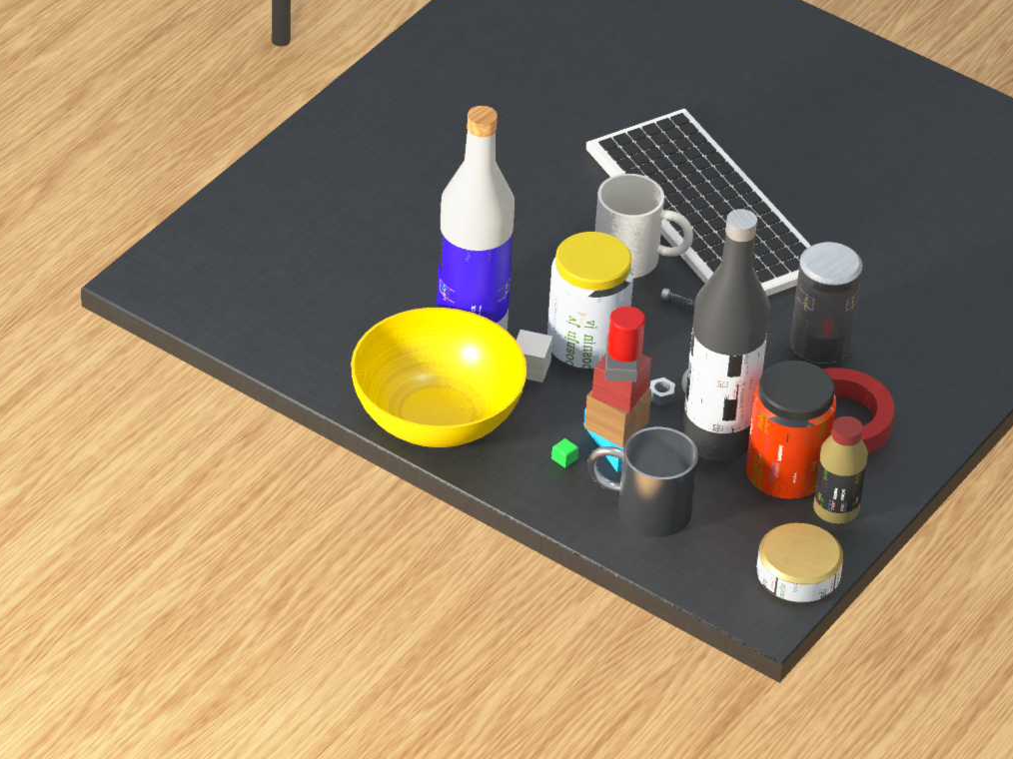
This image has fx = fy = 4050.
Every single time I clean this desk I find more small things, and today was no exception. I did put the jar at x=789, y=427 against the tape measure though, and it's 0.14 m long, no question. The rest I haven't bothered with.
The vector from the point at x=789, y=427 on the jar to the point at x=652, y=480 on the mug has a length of 0.15 m.
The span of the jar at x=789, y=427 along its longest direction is 0.14 m.
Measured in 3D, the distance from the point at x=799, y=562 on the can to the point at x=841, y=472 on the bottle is 0.11 m.
